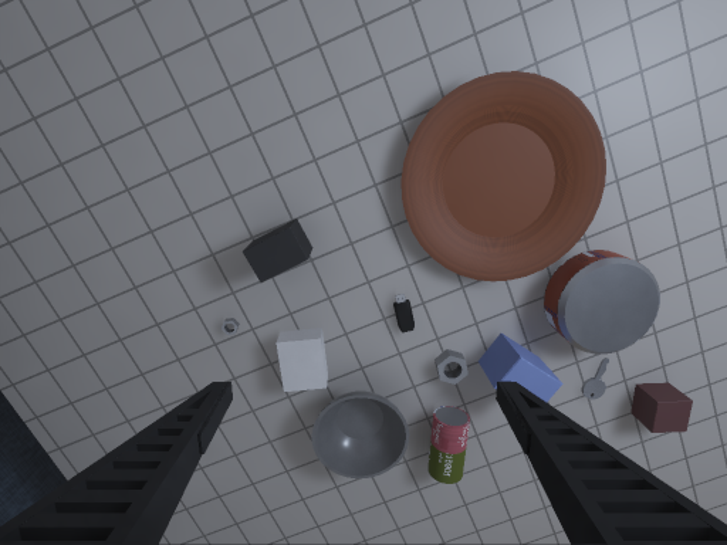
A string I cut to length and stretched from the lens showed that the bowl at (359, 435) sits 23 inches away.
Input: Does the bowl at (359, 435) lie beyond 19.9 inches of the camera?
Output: Yep.
